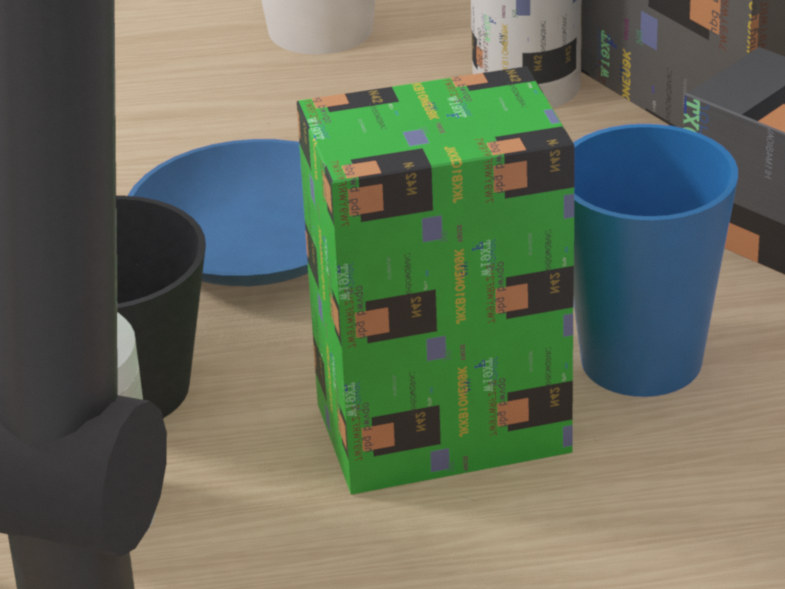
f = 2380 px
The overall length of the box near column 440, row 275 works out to 0.17m.
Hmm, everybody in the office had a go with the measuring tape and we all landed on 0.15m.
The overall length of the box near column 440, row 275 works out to 0.15m.
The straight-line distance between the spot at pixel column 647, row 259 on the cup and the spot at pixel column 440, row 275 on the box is 0.09m.
